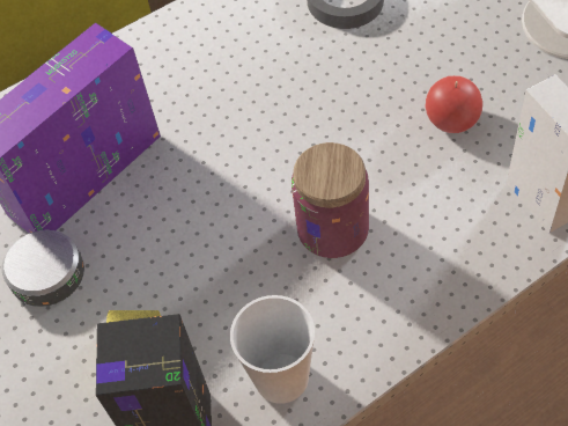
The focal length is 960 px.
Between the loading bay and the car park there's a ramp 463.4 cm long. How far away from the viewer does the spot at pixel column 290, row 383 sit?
Roughly 97.8 cm from the viewpoint.
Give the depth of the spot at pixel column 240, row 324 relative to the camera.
I'd say 97.4 cm.
